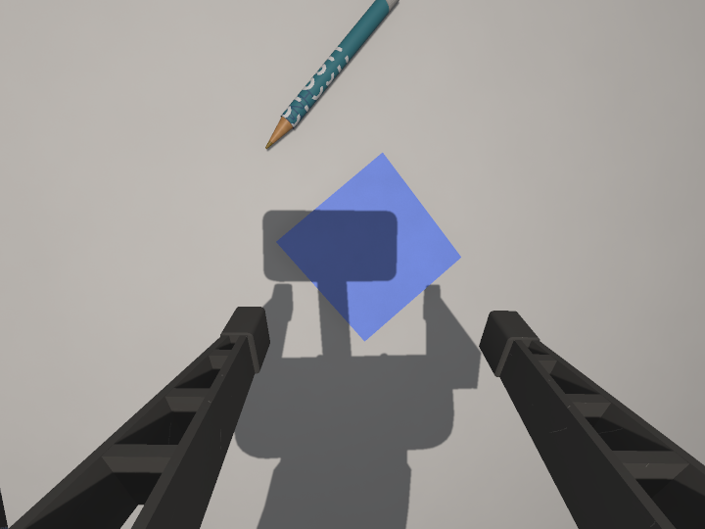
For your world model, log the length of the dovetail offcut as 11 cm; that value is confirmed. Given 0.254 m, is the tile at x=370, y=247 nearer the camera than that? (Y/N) Y
